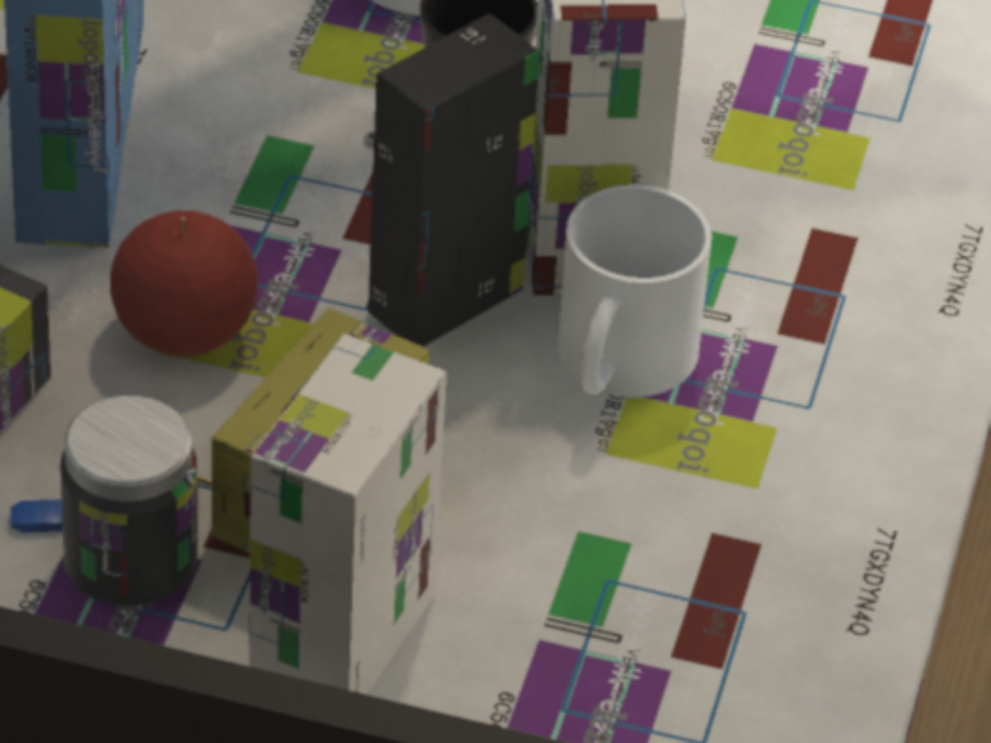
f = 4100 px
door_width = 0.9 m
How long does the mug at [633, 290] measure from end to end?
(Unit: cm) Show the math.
Depth ≈ 228.2 cm
Edges: (624, 394), (643, 187)
Apparent span = √((643 - 624)² + (394 - 187)²) = 208 px
Physical span = depth × apparent span / focal length = 228.2 × 208 / 4100 = 11.6 cm
